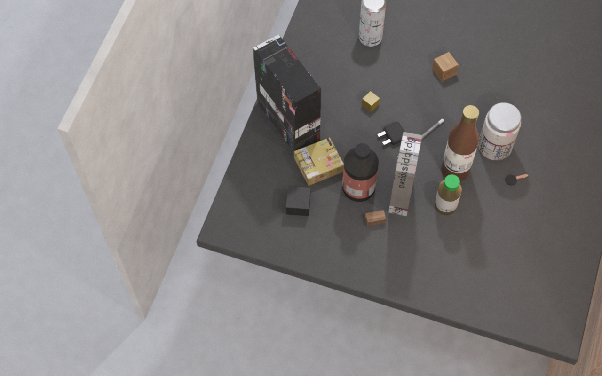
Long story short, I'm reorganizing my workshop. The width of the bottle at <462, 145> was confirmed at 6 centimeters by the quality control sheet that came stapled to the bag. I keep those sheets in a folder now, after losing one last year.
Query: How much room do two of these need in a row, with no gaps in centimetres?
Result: 12 centimeters.
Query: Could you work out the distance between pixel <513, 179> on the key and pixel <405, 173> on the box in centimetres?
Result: Approx. 33 centimeters.
